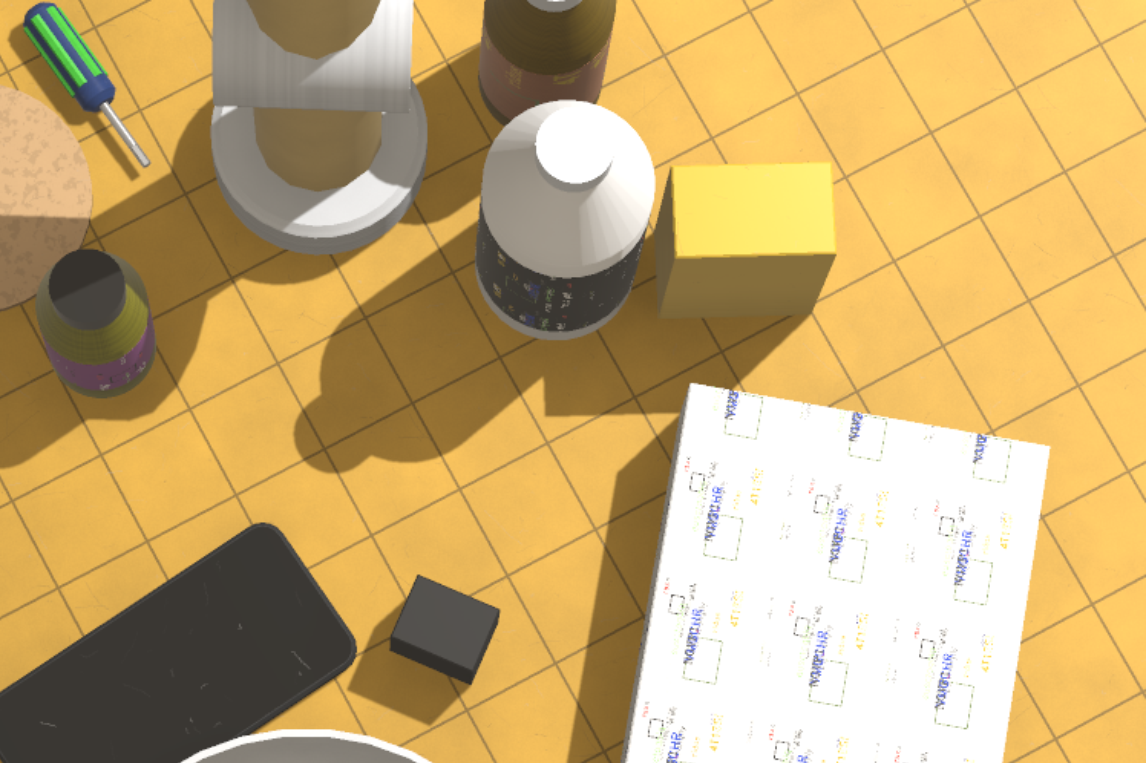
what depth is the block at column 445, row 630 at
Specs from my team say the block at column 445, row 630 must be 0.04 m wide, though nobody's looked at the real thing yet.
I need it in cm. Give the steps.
Real size ~ 3.7 cm
Endpoints: (402, 611), (487, 648)
Size in pixels = sqrt((487 - 402)**2 + (648 - 611)**2) = 93 px
Focal length ~ 4200 px
Distance = focal length * real size / size in pixels = 4200 * 3.7 / 93 = 167.1 cm
